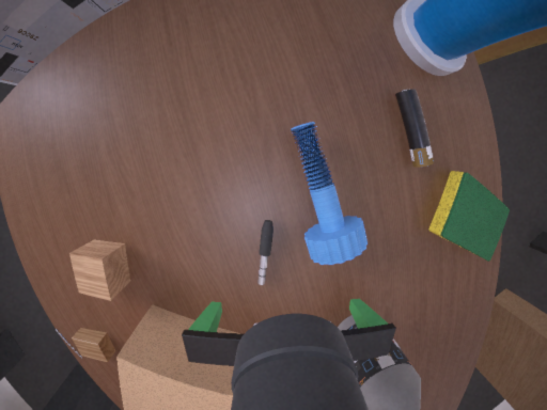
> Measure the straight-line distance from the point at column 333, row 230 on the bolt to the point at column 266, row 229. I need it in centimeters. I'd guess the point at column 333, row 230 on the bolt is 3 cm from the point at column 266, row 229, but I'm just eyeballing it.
The distance is about 5.5 centimetres.
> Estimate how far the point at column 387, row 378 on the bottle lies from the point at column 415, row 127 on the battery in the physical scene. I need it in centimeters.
Somewhere around 20.9 centimetres.
